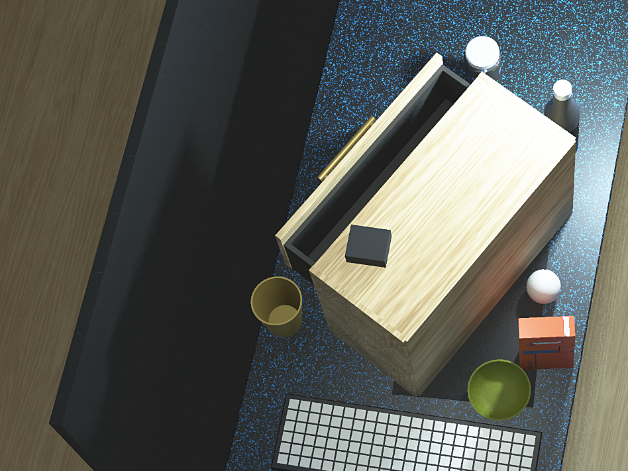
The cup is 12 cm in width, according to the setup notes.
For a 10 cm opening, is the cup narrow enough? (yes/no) no
